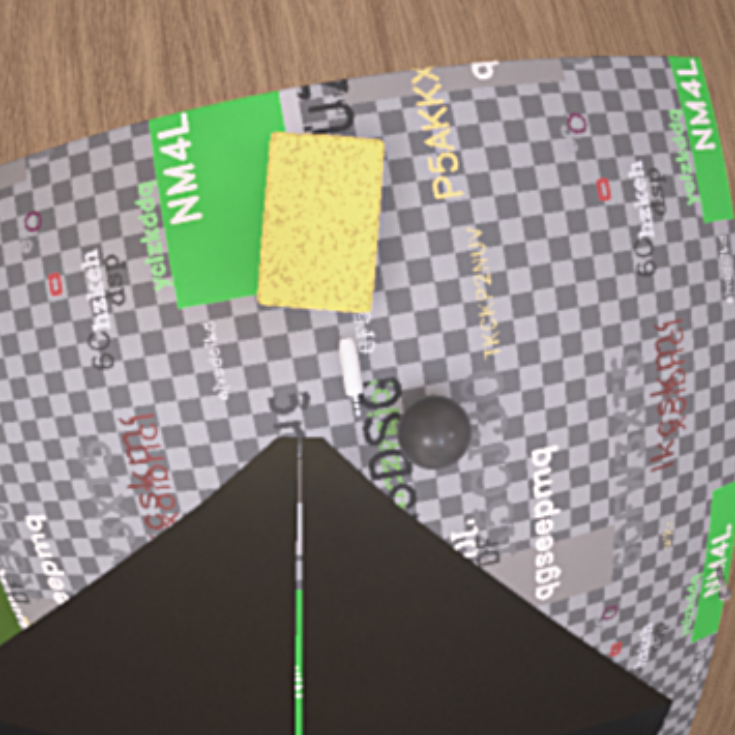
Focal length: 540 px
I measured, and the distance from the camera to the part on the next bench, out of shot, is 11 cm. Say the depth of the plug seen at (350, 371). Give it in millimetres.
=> 306 millimetres
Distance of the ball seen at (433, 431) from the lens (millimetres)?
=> 283 millimetres
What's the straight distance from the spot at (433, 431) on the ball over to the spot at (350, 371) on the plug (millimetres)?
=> 59 millimetres
